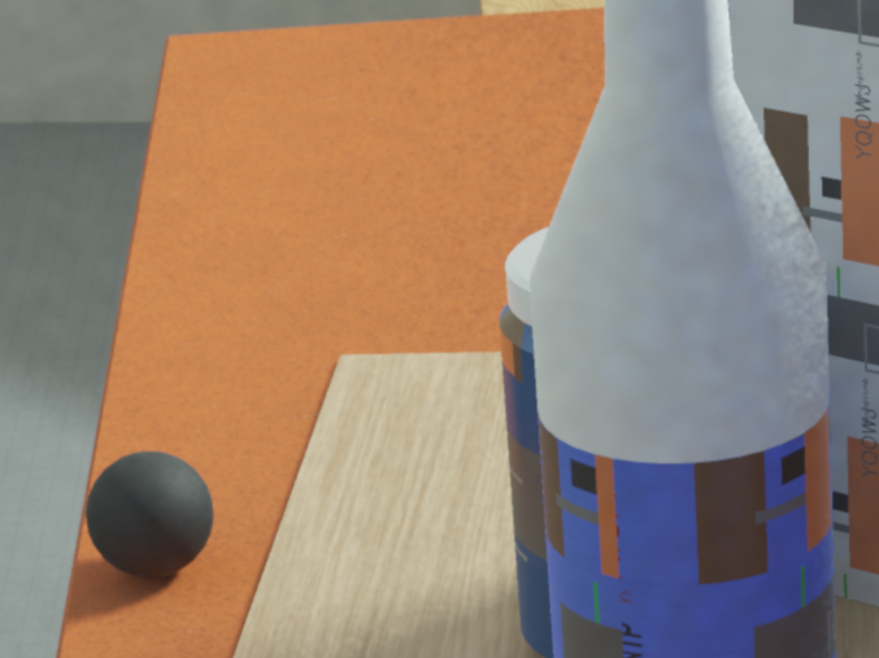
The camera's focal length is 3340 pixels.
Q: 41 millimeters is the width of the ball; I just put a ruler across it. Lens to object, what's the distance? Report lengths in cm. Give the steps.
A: Real size ≈ 4.1 cm (as stated)
Endpoints: (86, 513), (213, 513)
Size in pixels = 213 - 86 = 127 px
Distance from the camera = focal length · real size / size in pixels = 3340 · 4.1 / 127 = 107.8 cm
